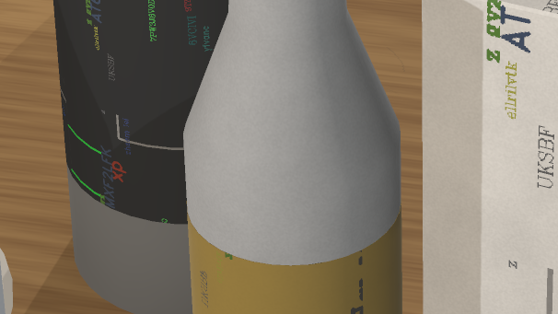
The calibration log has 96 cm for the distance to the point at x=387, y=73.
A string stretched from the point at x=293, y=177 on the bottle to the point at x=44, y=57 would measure 27.2 cm.
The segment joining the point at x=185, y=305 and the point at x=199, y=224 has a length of 12.8 cm.
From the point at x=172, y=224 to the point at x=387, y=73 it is 13.7 cm.
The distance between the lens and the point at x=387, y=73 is 96 cm.
